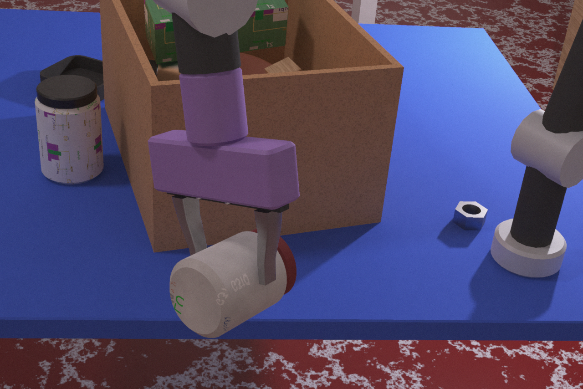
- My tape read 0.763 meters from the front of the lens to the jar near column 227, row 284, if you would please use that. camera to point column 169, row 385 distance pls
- 1.907 meters
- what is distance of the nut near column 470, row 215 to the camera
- 1.198 meters
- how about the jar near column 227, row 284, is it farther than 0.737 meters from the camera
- Yes
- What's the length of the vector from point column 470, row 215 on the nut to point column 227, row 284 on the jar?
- 0.534 meters
